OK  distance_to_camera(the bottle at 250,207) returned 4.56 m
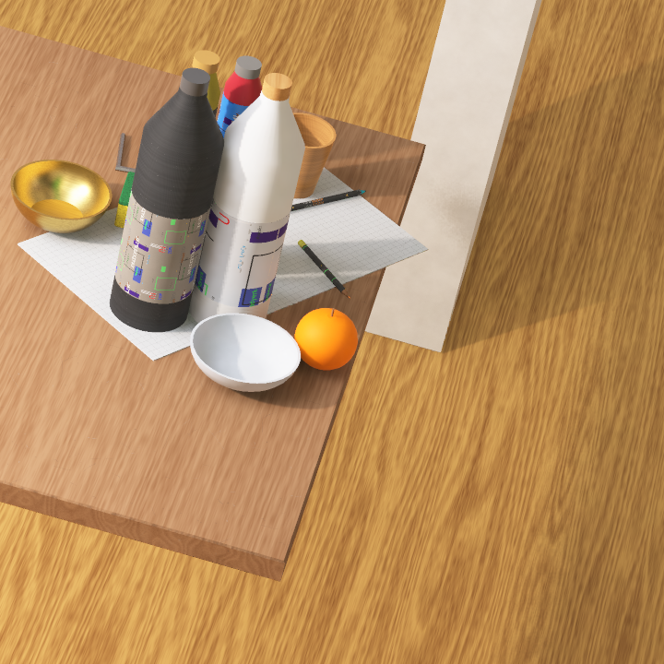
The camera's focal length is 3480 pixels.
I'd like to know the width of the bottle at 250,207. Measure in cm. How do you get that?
Distance = 456.0 cm (as stated)
Edge pixels: (214, 192), (290, 208)
Span in pixels = sqrt((290 - 214)^2 + (208 - 192)^2) = 78 px
True span = distance * span in pixels / focal length = 456.0 * 78 / 3480 = 10.2 cm
